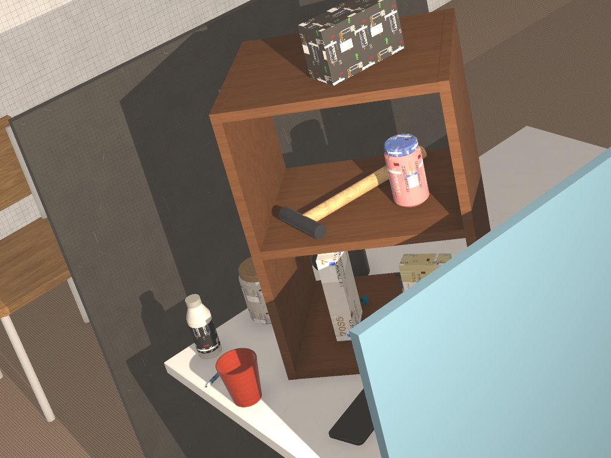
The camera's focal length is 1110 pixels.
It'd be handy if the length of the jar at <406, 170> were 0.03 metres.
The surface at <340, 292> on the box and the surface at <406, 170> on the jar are 0.29 metres apart.
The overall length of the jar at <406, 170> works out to 0.13 metres.
